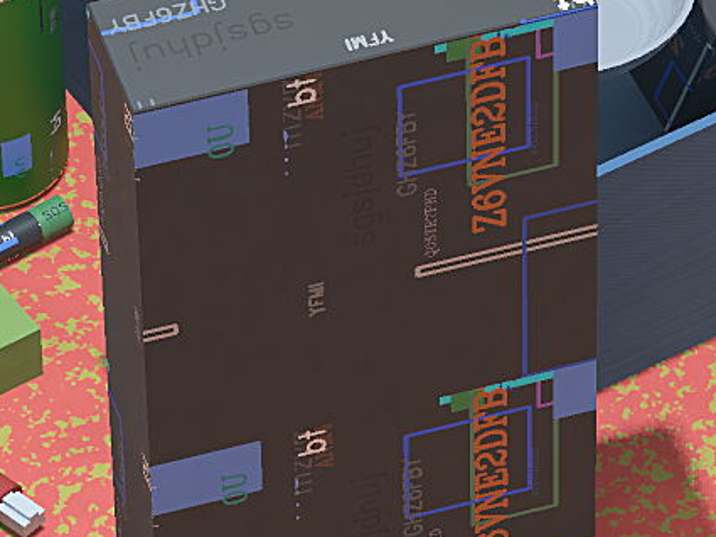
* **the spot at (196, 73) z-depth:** 3 m
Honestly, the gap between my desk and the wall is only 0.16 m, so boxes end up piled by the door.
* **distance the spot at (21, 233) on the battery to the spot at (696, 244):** 0.3 m
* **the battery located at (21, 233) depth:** 3.4 m
